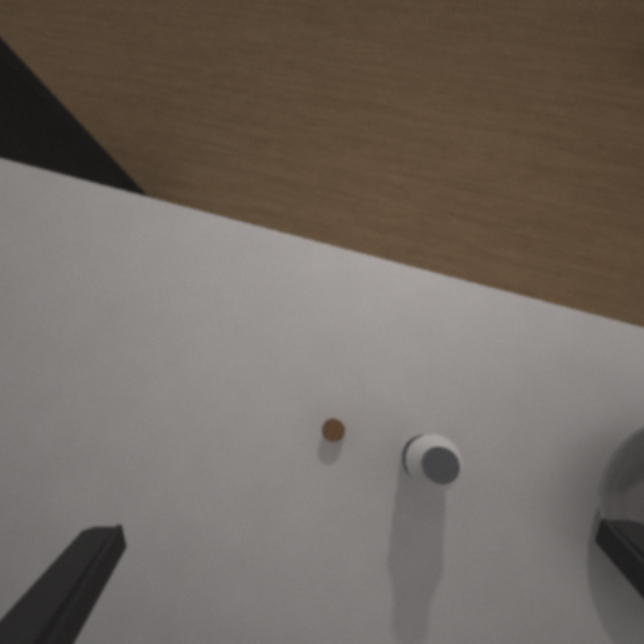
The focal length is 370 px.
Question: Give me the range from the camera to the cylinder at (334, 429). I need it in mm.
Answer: approx. 415mm

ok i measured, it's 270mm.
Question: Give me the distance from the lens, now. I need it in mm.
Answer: 270mm

